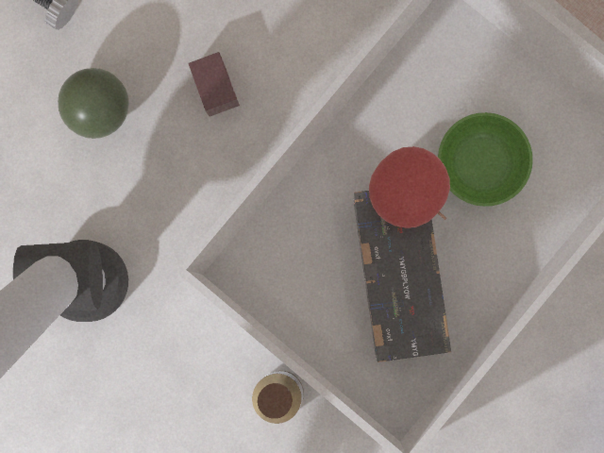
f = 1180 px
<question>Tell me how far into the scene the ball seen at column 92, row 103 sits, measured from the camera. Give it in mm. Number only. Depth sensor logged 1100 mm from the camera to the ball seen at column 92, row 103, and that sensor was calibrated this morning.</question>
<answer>1100</answer>
